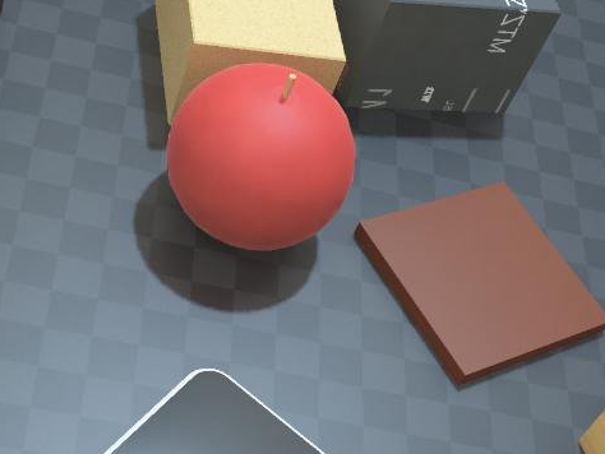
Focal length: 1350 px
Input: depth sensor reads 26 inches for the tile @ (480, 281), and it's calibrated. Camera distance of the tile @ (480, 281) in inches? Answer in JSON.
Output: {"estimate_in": 26}
